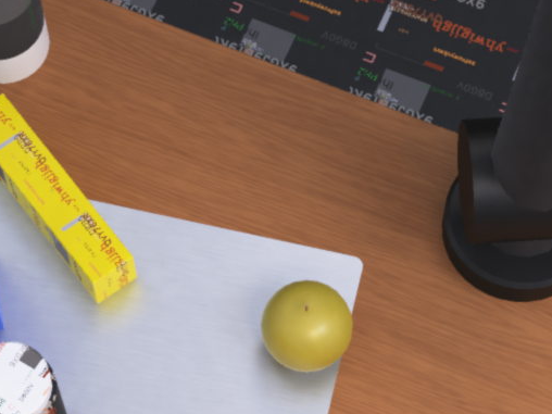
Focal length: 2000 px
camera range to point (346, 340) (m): 1.6
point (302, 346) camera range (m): 1.5
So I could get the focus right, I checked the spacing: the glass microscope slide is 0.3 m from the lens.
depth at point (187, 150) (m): 1.7
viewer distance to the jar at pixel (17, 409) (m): 1.4
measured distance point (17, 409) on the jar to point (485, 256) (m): 0.4
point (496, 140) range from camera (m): 1.5
